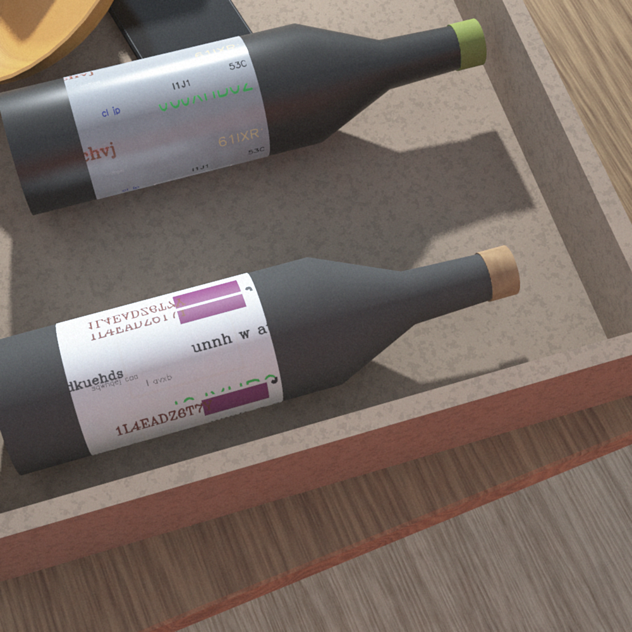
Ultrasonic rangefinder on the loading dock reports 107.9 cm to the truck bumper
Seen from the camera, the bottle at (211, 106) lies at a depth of 70.2 cm.
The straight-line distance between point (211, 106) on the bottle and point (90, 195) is 9.2 cm.
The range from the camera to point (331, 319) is 64.5 cm.
